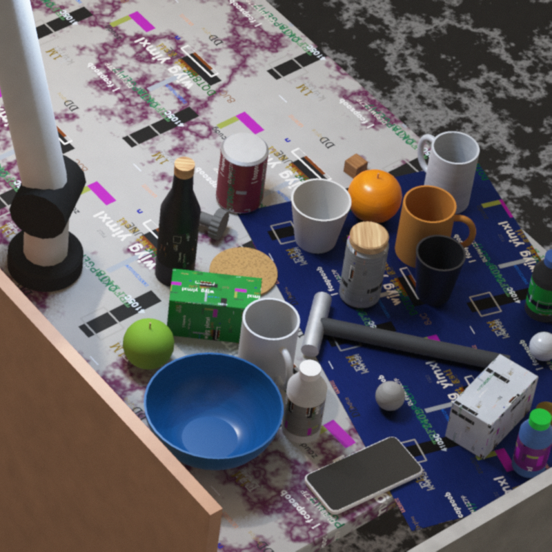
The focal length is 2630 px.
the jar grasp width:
0.2ft.
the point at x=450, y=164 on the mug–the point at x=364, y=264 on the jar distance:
0.8ft.
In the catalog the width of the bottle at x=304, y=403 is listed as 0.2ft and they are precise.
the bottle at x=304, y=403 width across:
0.2ft.
